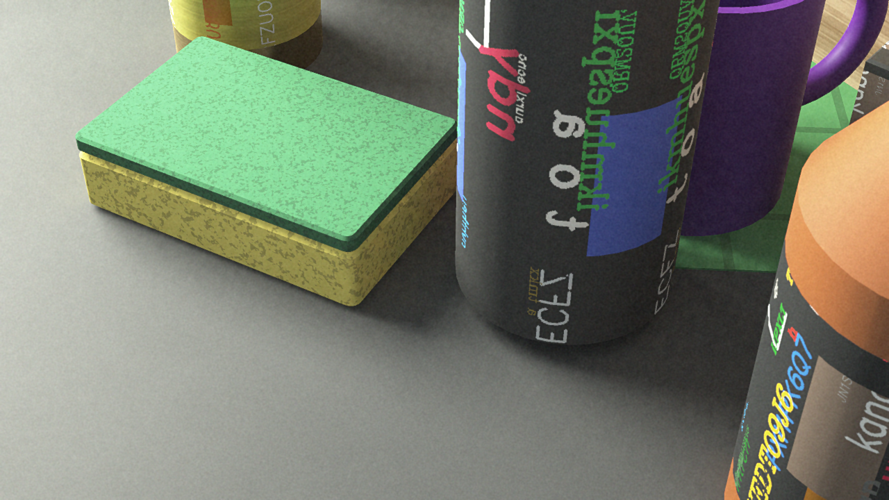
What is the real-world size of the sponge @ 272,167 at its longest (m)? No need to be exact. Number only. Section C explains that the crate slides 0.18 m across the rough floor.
0.1

